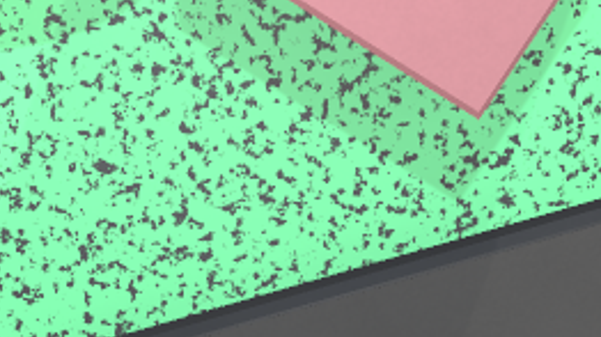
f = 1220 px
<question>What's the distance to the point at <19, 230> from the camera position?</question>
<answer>7.5 inches.</answer>
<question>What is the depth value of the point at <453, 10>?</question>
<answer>6.5 inches.</answer>
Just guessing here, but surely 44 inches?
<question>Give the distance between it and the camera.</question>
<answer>6.5 inches.</answer>
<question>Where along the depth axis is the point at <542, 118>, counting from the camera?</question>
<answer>7.6 inches.</answer>
